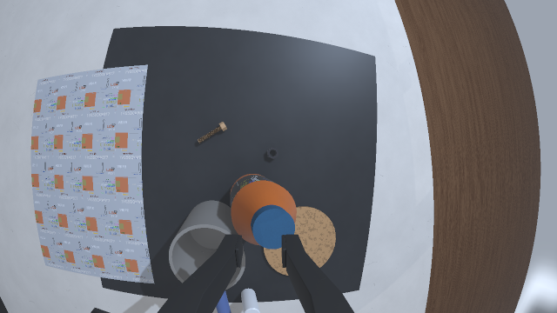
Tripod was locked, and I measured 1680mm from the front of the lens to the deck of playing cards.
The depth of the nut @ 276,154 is 294mm.
